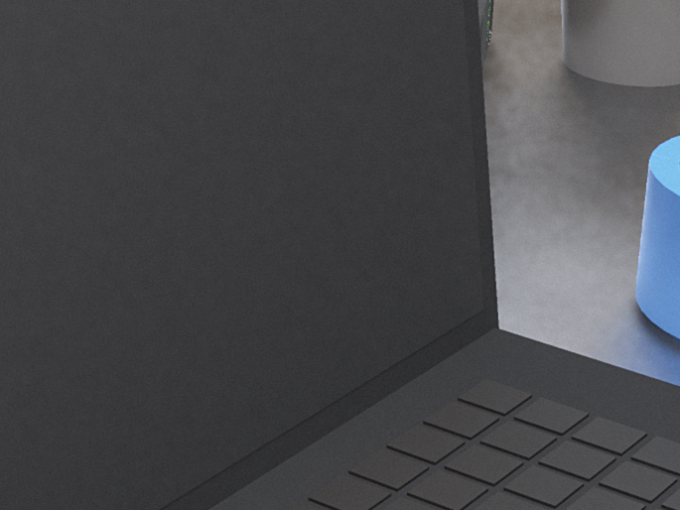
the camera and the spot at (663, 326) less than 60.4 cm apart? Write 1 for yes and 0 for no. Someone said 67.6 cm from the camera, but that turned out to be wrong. 0
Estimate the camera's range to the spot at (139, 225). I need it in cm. around 53.4 cm
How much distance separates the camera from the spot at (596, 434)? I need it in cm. around 61.9 cm
